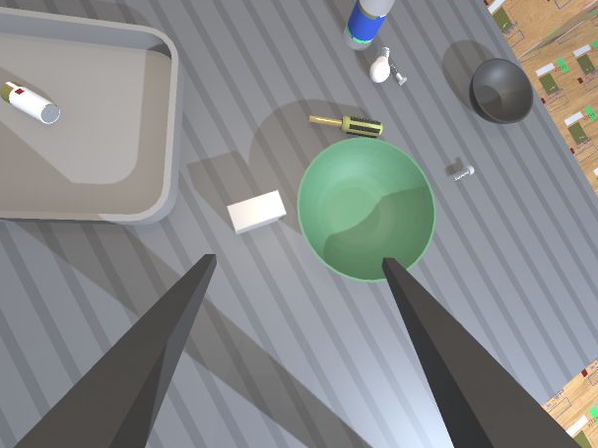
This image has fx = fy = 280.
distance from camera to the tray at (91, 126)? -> ~35.3 cm
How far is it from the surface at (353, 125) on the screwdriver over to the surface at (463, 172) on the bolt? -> ~18.9 cm
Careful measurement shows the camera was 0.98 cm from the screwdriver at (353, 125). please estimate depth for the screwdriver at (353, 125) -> 0.98 cm can't be right. It looks like about 39.7 cm.
